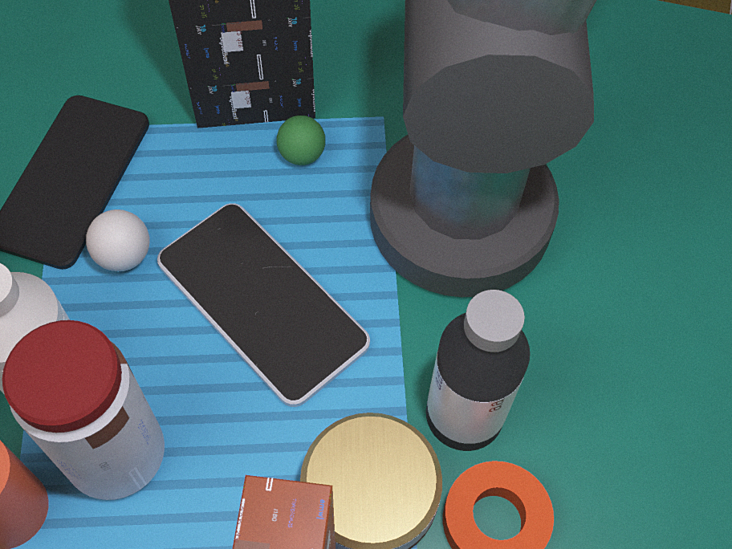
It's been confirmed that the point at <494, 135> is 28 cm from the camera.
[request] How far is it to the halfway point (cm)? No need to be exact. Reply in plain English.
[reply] That would be 14 cm.
